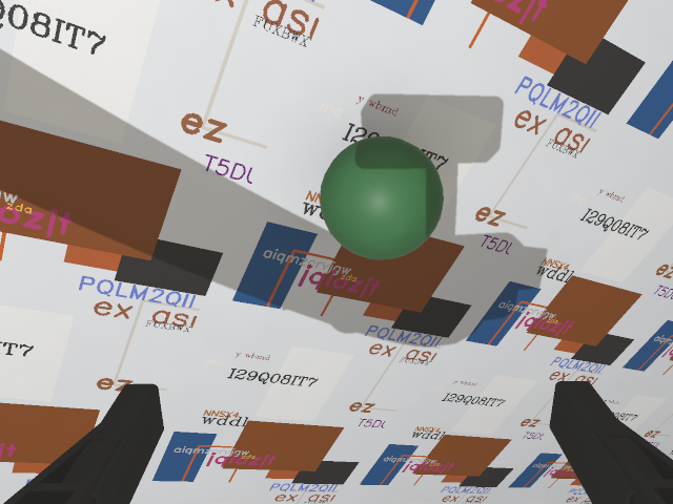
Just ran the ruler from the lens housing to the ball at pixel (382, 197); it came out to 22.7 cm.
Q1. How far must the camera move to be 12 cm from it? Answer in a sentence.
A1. It works out to 10.7 cm.

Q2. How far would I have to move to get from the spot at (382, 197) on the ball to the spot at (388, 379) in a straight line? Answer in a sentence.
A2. The spot at (382, 197) on the ball and the spot at (388, 379) are 19.3 cm apart.

